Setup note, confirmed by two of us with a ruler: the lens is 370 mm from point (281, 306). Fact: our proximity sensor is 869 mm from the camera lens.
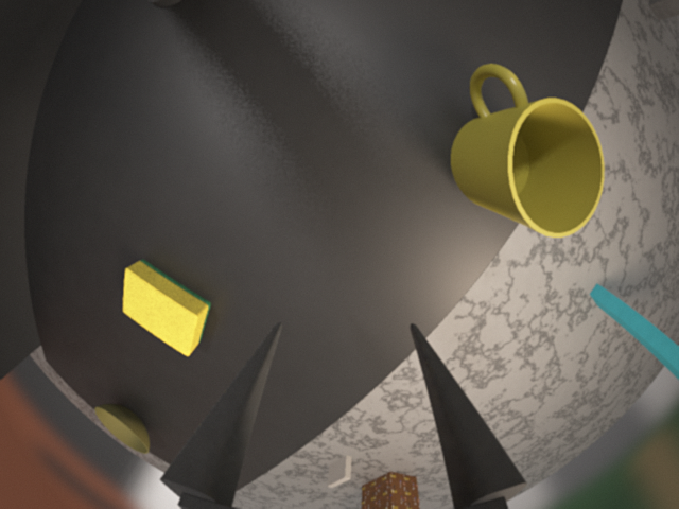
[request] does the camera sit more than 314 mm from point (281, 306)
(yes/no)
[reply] yes
